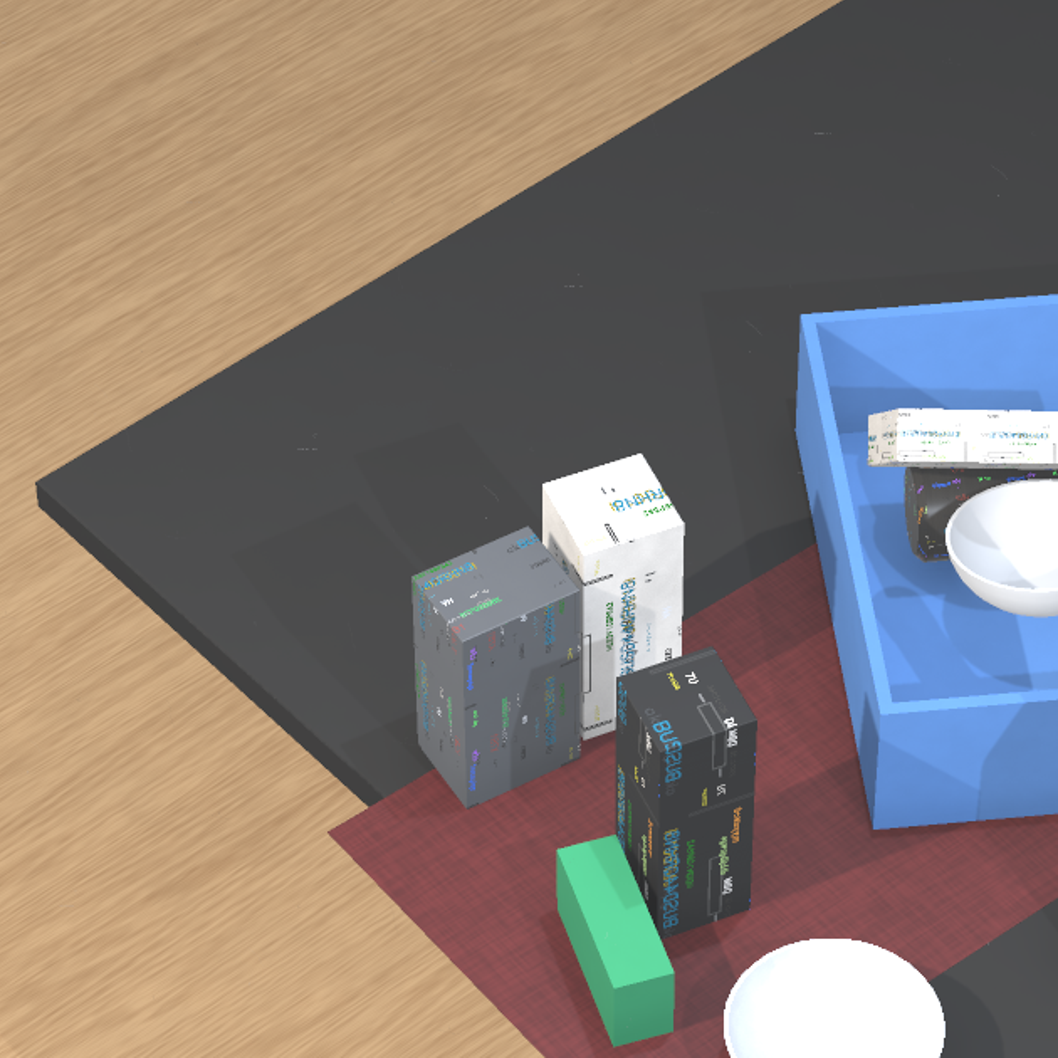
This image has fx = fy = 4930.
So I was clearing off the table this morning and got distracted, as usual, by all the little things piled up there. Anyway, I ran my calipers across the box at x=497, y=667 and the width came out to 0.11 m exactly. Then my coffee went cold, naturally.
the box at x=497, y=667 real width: 0.11 m
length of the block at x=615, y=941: 0.13 m
